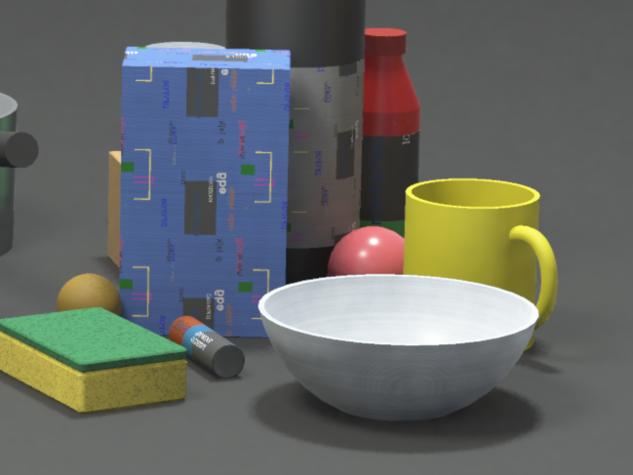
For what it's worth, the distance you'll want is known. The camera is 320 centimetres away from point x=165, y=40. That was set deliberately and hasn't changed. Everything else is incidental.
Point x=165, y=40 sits 320 centimetres from the camera.
